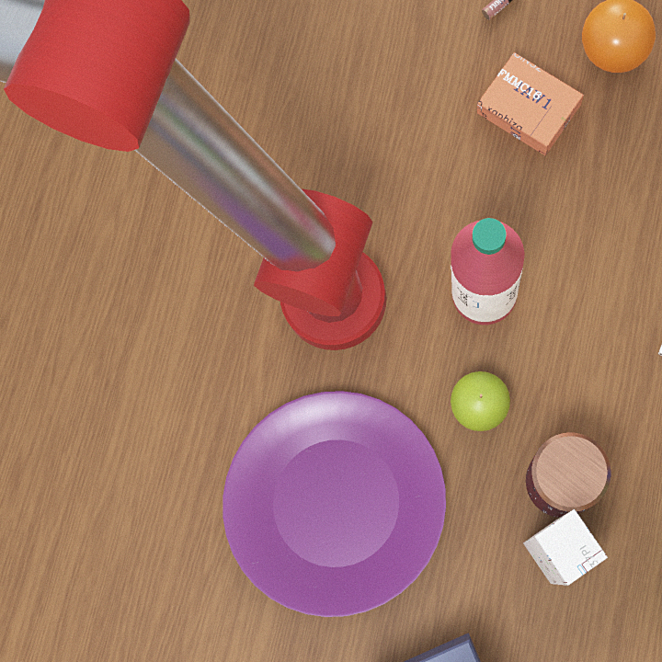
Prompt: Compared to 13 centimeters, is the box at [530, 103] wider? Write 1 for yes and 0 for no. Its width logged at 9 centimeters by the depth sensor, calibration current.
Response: 0

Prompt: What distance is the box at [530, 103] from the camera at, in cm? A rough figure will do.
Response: It's 113 centimeters away.

